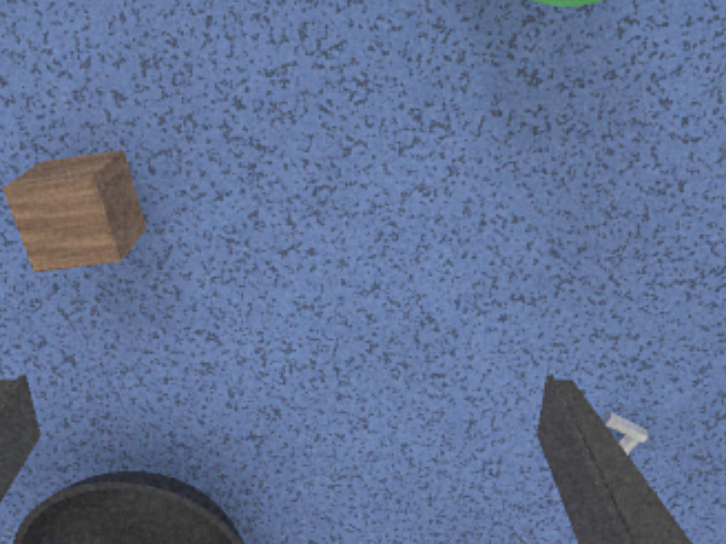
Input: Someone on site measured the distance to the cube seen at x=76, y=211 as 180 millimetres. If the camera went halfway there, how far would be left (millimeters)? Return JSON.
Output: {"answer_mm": 90}
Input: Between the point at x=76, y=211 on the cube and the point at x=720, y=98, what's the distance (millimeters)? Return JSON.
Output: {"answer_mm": 184}
